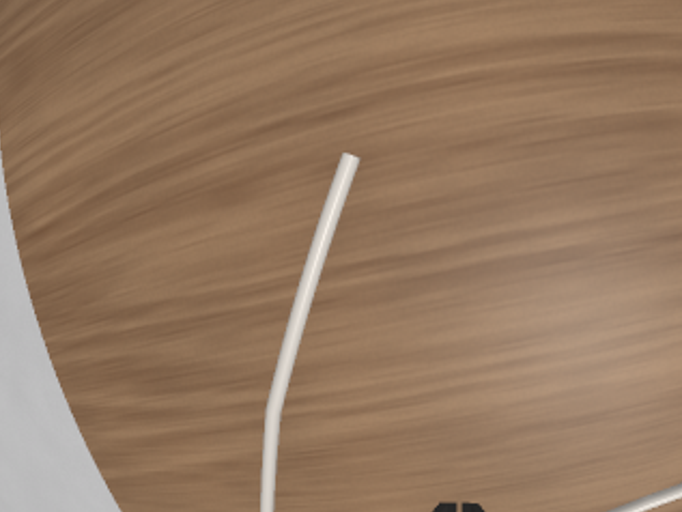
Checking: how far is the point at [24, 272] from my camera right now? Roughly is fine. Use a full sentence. The distance between the lens and the point at [24, 272] is 10 centimeters.
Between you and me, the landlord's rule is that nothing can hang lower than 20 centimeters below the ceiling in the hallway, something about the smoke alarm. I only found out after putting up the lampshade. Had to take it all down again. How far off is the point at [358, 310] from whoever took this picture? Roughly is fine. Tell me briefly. The point at [358, 310] sits 8 centimeters from the camera.
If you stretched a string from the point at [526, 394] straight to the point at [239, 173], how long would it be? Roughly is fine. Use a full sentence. The segment joining the point at [526, 394] and the point at [239, 173] has a length of 7 centimeters.
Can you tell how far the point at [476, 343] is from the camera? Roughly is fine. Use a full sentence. Measured from the camera, the point at [476, 343] is 8 centimeters away.
